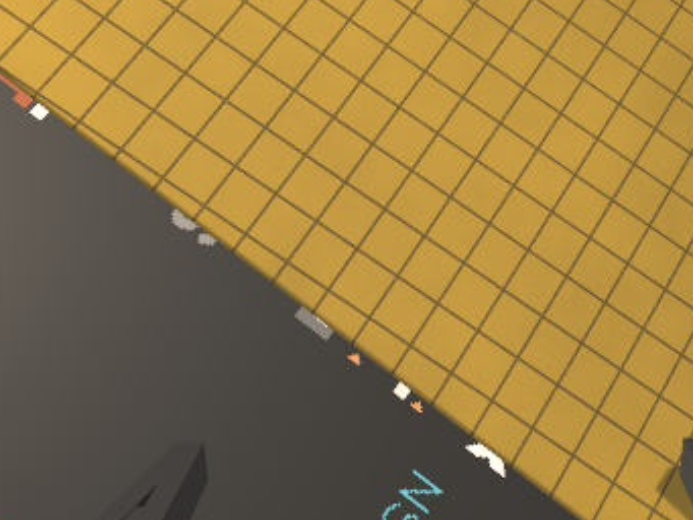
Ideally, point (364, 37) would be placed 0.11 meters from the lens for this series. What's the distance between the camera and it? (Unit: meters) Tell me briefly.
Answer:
It's 0.189 meters away.
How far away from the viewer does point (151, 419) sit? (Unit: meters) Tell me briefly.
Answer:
The depth is 0.182 meters.
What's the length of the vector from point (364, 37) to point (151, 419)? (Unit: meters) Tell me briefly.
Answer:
That's roughly 0.113 meters.
